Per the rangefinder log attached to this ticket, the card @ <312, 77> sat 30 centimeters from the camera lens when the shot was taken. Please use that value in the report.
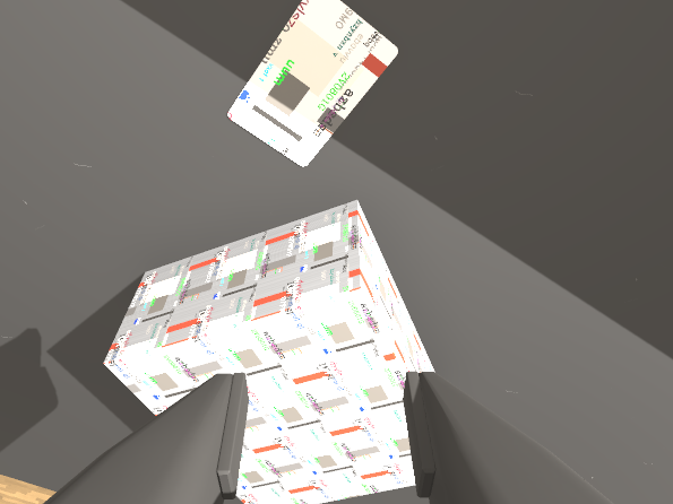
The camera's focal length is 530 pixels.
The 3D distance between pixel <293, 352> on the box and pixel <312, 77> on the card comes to 16 centimeters.
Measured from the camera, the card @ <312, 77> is 30 centimeters away.
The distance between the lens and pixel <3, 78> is 30 centimeters.
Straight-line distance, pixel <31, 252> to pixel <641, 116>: 41 centimeters.
